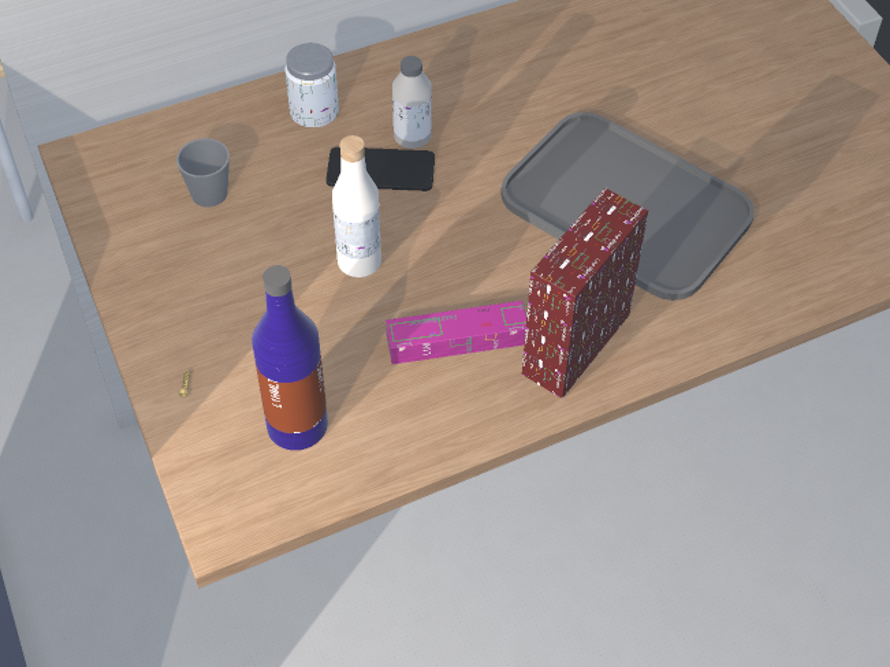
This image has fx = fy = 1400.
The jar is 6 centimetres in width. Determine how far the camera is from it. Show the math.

True span ≈ 6.0 cm (your figure)
Edge pixels: (288, 86), (335, 82)
Span in the image = √((335 - 288)² + (86 - 82)²) = 47 px
Depth = focal length · true span / span in the image = 1400 · 6.0 / 47 = 178.7 cm
